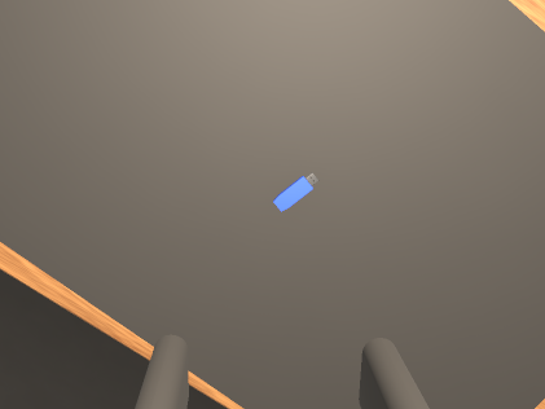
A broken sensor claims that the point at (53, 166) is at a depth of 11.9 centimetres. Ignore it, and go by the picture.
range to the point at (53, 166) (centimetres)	44.6
